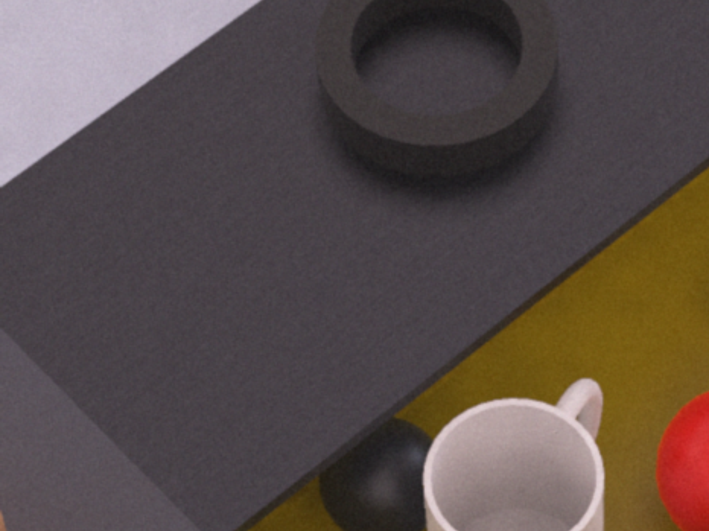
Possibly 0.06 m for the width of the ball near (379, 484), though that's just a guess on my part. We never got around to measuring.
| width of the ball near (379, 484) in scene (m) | 0.05 |
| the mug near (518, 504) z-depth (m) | 1.58 |
